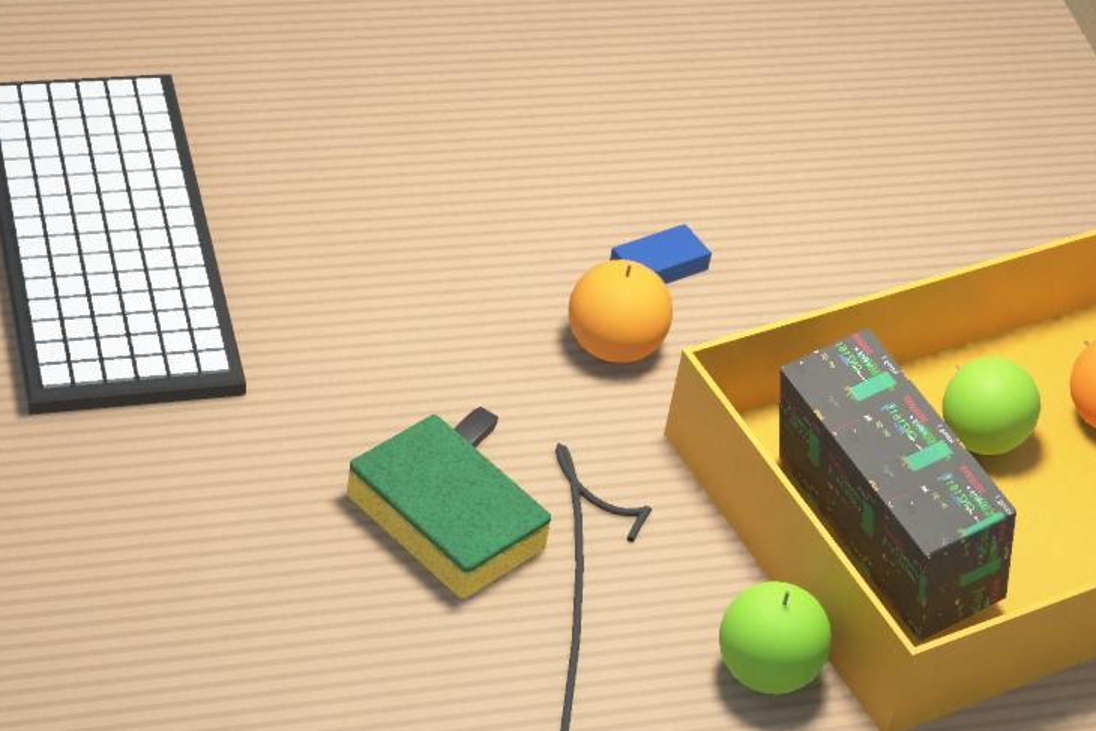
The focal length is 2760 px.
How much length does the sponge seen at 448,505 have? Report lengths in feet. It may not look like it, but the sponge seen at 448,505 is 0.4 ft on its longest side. 0.4
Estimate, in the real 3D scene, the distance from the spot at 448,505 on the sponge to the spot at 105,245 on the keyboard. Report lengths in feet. 1.1
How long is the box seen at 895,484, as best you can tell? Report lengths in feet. 0.7
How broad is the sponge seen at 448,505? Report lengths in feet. 0.3
